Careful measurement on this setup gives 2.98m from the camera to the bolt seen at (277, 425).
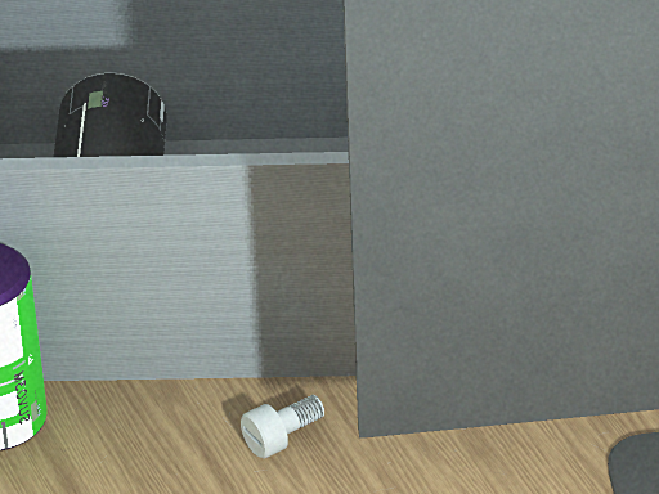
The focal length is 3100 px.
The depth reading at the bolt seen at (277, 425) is 2.98m.
